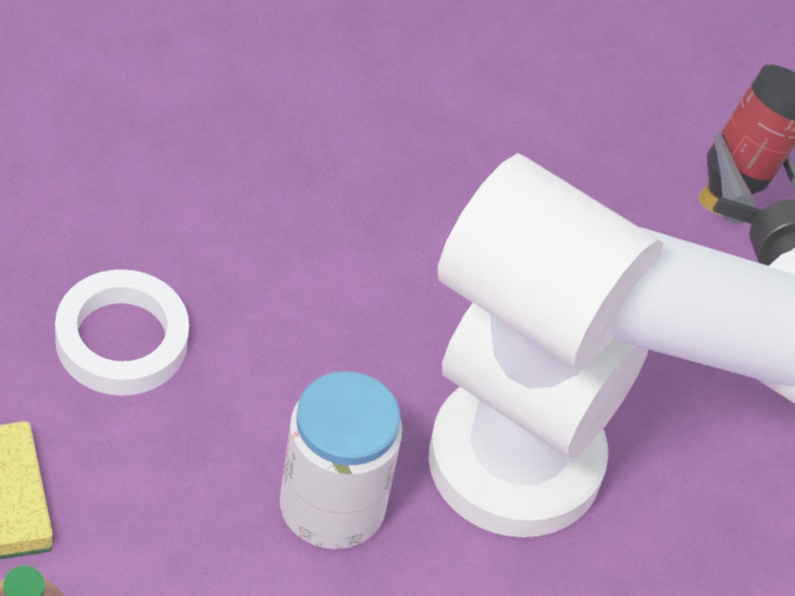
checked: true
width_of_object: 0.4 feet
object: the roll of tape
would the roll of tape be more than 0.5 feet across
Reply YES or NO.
NO.

